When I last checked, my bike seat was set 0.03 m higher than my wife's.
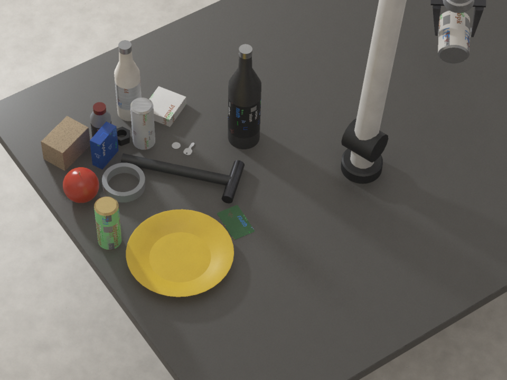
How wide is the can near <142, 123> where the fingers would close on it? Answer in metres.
0.05

